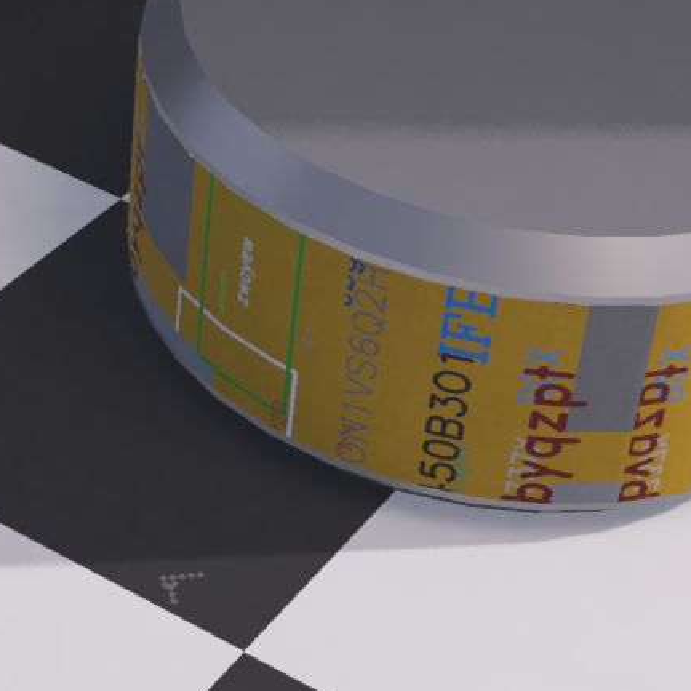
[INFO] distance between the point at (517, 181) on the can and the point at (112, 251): 61 millimeters.
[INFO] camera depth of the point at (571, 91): 246 millimeters.
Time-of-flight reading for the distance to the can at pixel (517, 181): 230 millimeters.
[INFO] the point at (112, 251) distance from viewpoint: 273 millimeters.
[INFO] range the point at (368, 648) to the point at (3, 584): 35 millimeters.
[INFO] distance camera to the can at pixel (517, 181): 230 millimeters.
